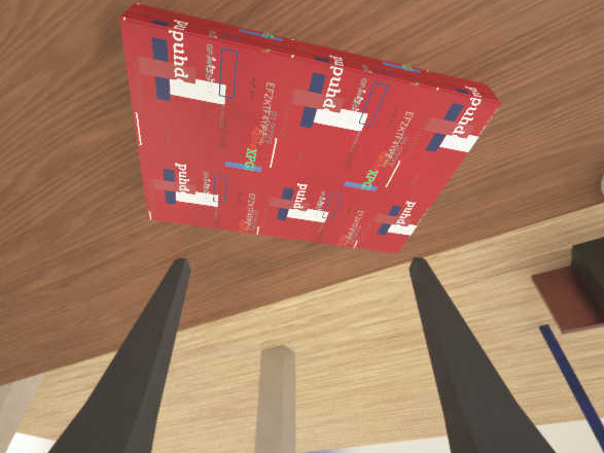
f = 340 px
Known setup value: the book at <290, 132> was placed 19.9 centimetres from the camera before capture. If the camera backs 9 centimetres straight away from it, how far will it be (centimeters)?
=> It works out to 28.9 centimetres.
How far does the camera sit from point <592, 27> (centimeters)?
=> 18.2 centimetres from the camera.
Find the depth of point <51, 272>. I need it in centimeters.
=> The camera is 33.3 centimetres from point <51, 272>.
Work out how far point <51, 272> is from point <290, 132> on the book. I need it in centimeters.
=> It comes to 29.2 centimetres.
